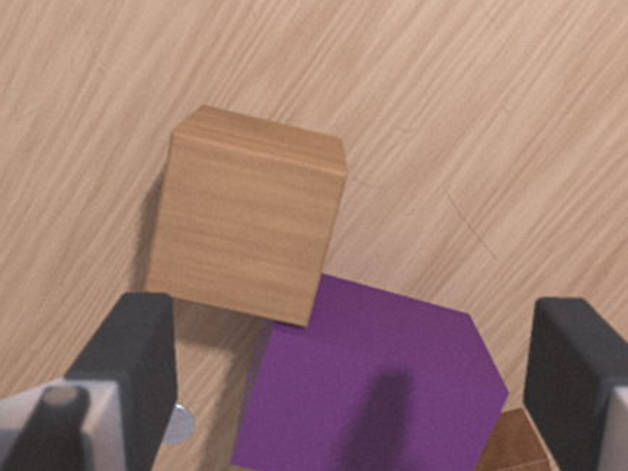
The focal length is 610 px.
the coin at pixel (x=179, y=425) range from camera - 11.2 inches.
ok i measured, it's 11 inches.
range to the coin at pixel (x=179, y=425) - 11 inches.
